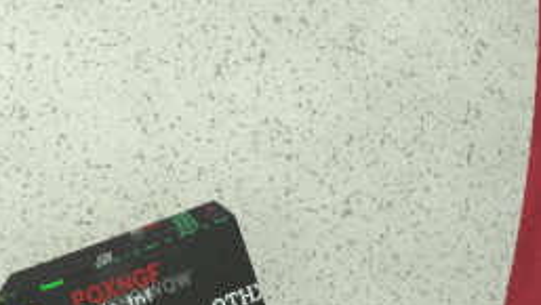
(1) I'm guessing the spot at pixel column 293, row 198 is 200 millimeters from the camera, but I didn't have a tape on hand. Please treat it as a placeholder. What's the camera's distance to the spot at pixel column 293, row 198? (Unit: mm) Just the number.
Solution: 277
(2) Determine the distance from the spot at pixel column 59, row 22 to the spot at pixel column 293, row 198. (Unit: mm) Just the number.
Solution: 128
